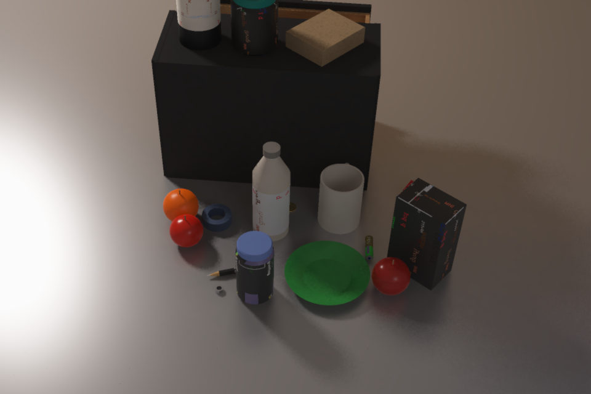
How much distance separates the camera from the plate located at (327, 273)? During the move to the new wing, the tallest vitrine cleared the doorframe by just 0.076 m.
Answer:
1.4 m from the camera.
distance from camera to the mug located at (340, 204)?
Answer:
1.5 m.
